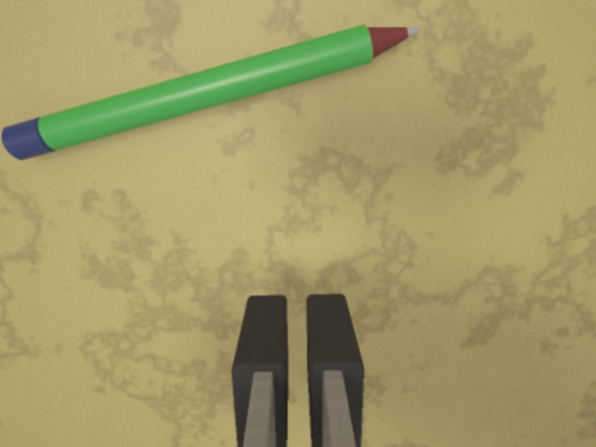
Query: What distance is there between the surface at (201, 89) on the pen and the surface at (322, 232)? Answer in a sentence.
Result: Between the surface at (201, 89) on the pen and the surface at (322, 232), the distance is 2.3 inches.
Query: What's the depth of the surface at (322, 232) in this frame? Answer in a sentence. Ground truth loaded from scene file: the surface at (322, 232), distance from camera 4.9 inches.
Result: The distance from the camera to the surface at (322, 232) is 4.9 inches.
